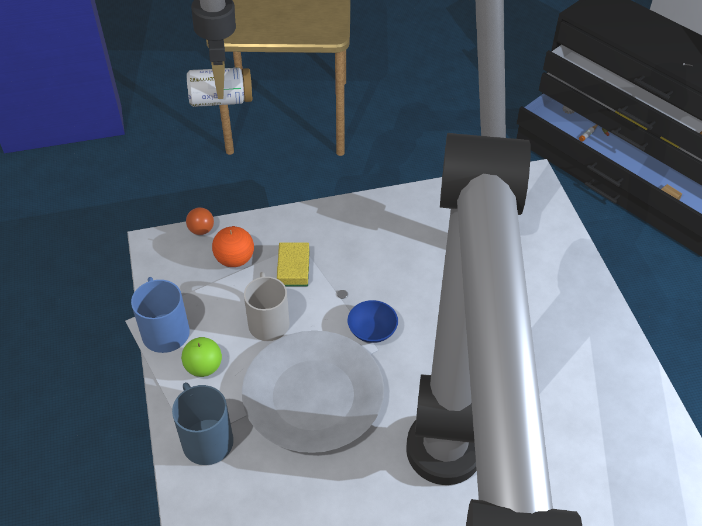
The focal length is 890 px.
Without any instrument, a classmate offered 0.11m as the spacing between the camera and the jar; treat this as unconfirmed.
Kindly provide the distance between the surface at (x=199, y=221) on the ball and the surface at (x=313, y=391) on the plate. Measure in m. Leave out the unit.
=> 0.45
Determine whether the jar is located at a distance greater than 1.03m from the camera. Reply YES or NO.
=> YES
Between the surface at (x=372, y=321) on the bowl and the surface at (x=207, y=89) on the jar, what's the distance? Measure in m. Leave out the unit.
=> 0.53
